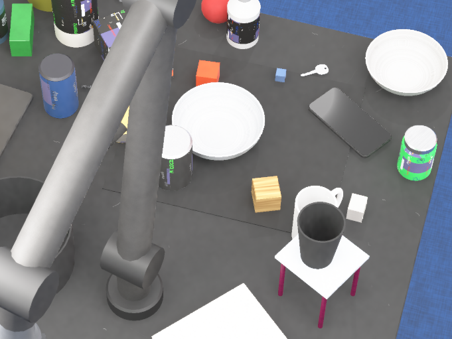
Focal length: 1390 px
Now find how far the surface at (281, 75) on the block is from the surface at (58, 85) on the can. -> That's roughly 0.43 m.
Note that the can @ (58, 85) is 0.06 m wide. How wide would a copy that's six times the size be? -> Going by the figure you gave, it's 0.36 m.
